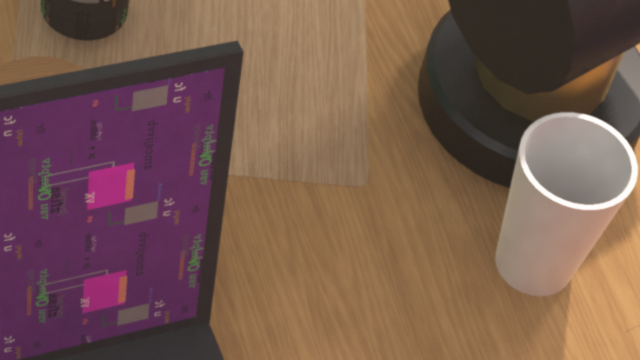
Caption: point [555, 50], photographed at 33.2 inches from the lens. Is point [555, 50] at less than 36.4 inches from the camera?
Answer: Yes.
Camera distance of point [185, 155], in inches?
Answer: About 29.7 inches.
